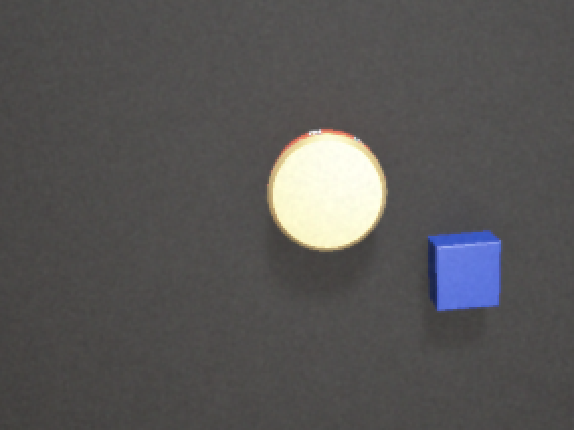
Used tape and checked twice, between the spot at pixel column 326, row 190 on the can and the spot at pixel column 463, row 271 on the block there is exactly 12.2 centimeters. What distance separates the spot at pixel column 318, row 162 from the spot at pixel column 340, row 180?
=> 2 centimeters
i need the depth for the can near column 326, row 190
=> 36.8 centimeters
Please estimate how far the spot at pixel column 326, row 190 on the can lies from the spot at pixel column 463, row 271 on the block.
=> 12.2 centimeters
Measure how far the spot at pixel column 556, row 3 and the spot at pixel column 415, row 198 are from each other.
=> 16.3 centimeters
